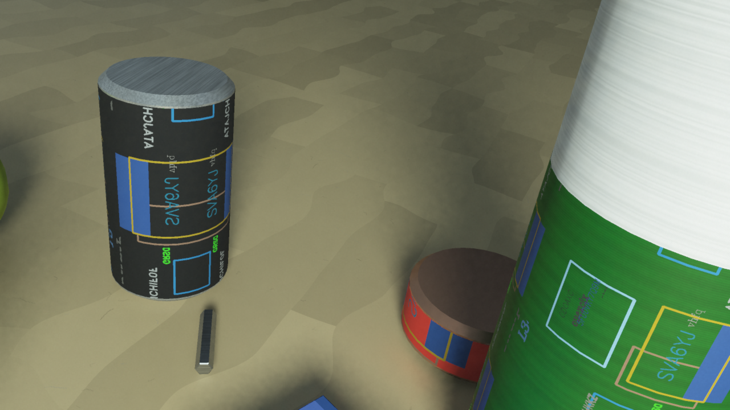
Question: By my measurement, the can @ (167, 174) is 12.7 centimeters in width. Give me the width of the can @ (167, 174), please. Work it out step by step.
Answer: Physical size = 12.7 cm (as stated)
So the width is 12.7 cm.
